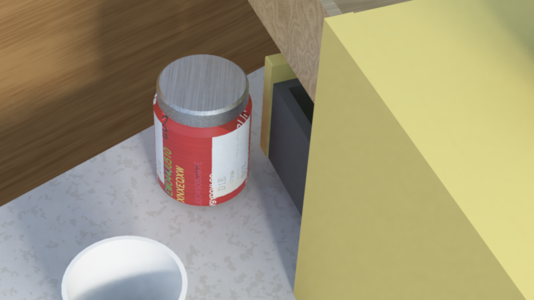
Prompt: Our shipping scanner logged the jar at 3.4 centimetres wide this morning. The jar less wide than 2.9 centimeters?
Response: no

